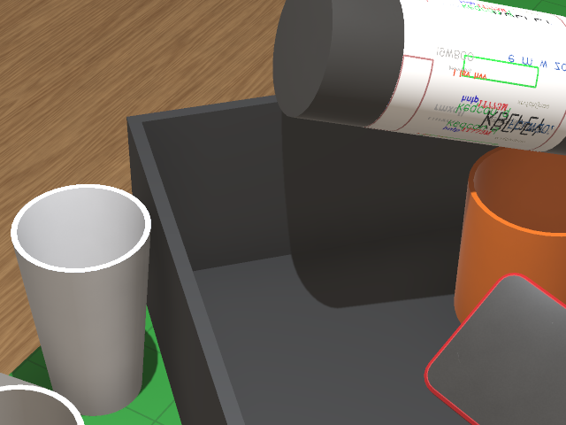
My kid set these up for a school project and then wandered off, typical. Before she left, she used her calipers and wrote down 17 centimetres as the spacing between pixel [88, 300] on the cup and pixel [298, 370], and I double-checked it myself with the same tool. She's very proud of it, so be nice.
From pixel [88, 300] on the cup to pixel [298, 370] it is 17 centimetres.
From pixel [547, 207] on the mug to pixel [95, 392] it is 33.8 centimetres.
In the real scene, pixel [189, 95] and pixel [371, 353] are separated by 214.9 centimetres, point to point.
